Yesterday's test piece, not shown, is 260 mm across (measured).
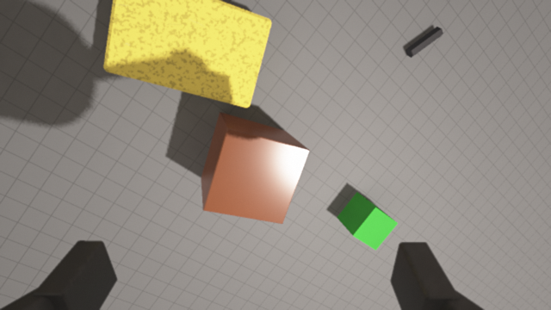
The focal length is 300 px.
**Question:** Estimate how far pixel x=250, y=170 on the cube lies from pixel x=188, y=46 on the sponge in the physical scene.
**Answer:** 83 mm

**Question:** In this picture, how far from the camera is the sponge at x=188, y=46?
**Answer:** 178 mm

